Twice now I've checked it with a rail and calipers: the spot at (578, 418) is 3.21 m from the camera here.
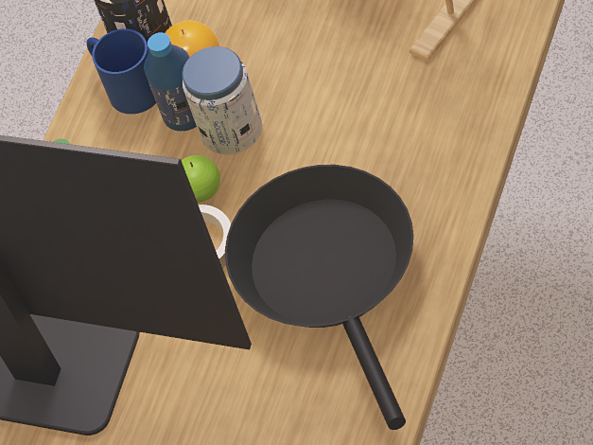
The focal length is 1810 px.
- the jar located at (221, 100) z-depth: 2.57 m
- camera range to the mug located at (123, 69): 2.79 m
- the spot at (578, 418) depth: 3.21 m
